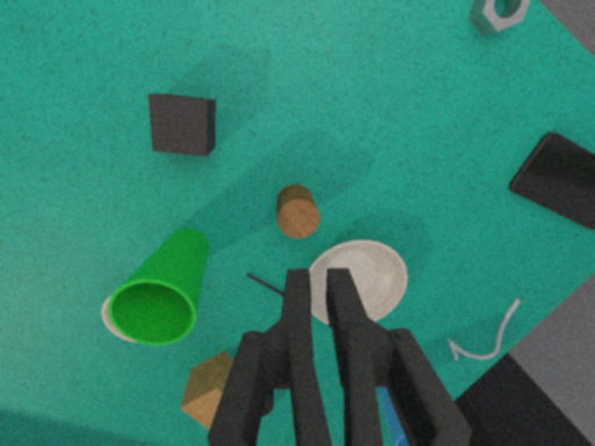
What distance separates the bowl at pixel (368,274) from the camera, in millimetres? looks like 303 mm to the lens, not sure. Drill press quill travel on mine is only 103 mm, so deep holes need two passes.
373 mm.
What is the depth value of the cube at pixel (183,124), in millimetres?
244 mm.
